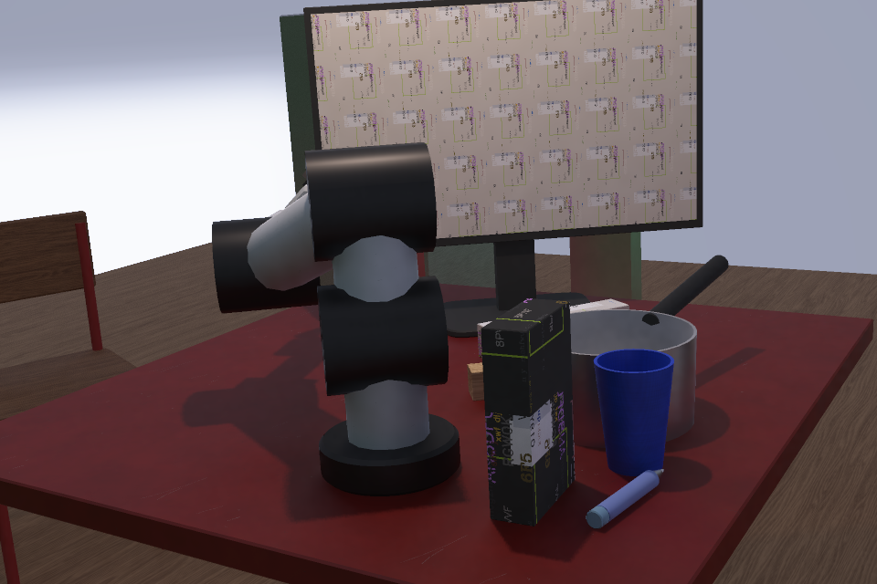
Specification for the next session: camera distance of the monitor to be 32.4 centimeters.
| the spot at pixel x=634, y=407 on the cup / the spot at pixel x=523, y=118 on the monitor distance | 61.3 centimeters |
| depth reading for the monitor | 144.5 centimeters |
